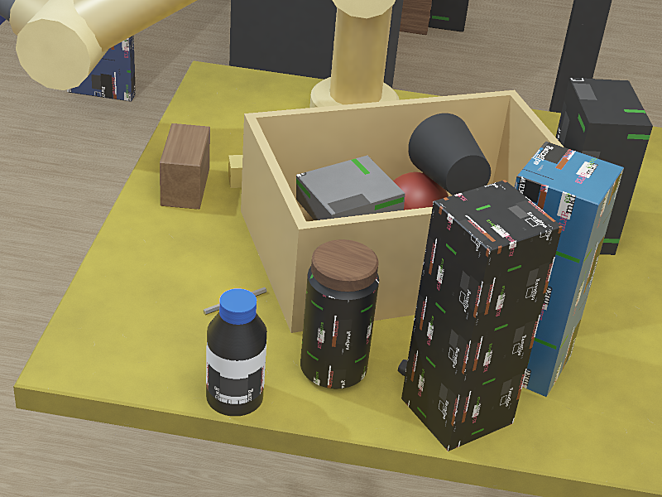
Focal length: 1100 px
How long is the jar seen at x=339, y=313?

about 13.3 centimetres

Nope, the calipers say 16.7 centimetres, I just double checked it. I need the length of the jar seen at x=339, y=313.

16.7 centimetres

